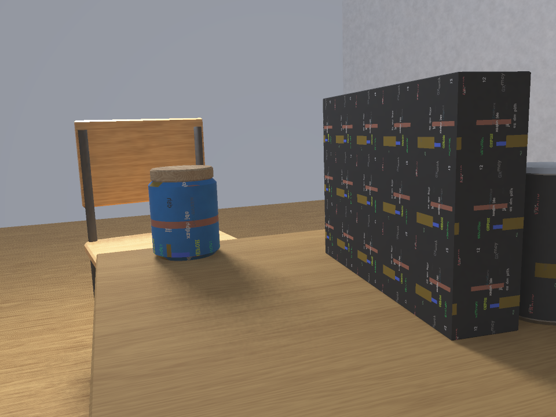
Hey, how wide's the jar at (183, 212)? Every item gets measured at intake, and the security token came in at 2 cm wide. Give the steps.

Depth ≈ 60.9 cm
Endpoints: (151, 214), (218, 211)
Apparent size = √((218 - 151)² + (214 - 211)²) = 67 px
Focal length ≈ 490 px
Physical size = depth × apparent size / focal length = 60.9 × 67 / 490 = 8.3 cm
